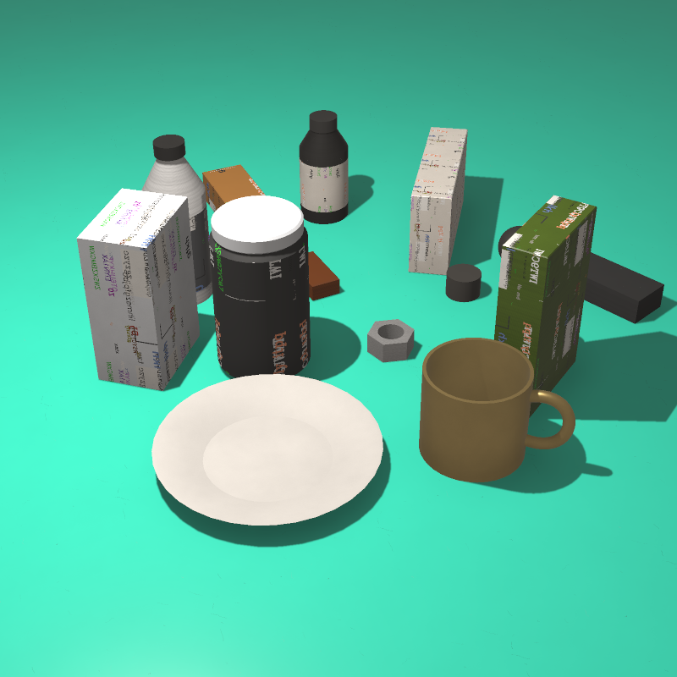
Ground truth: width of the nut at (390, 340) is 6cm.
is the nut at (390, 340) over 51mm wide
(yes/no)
Yes.
